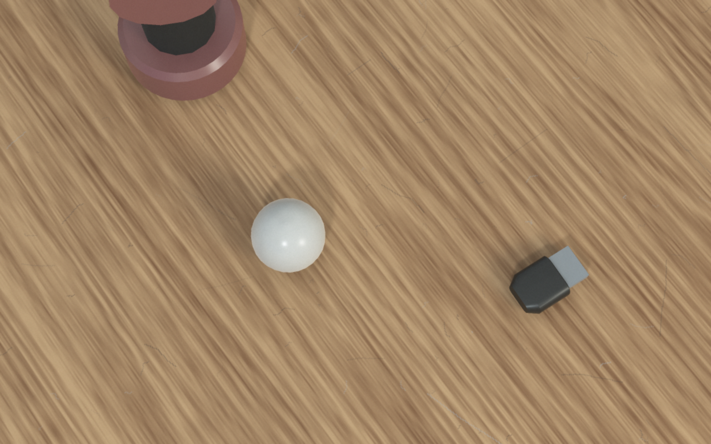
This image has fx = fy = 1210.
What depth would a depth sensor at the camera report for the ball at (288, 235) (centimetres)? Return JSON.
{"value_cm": 67.8}
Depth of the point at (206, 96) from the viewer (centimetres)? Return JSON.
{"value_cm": 74.6}
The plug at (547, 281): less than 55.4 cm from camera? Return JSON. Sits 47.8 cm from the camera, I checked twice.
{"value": true}
